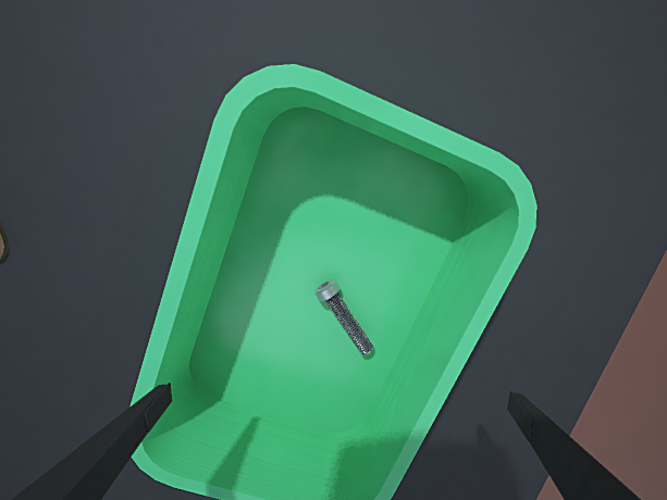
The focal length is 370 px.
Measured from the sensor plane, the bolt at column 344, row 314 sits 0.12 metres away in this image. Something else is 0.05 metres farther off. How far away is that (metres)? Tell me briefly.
That would be 0.17 metres.
